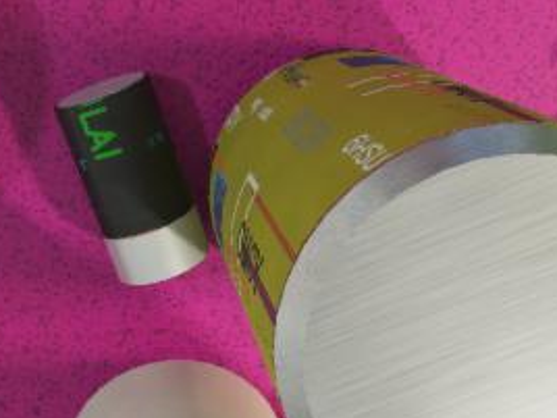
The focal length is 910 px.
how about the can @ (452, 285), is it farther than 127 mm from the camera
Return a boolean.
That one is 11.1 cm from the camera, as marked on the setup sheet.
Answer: false
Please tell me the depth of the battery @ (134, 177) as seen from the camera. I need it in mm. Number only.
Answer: 162
